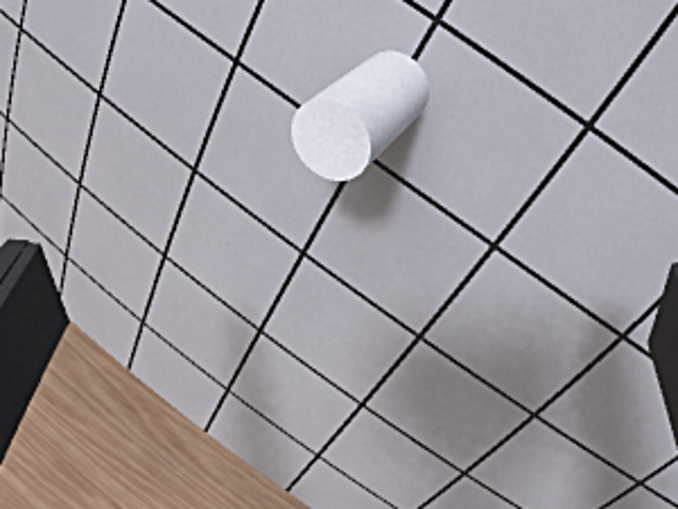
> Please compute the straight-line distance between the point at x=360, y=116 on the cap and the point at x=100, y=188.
4.6 in.
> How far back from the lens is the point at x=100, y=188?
8.1 in.
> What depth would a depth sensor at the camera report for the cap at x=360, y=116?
4.6 in.
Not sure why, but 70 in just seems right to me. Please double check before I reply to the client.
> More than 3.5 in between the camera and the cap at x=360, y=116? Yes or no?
Yes.
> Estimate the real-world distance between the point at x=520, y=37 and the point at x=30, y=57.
5.7 in.
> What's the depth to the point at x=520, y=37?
4.9 in.
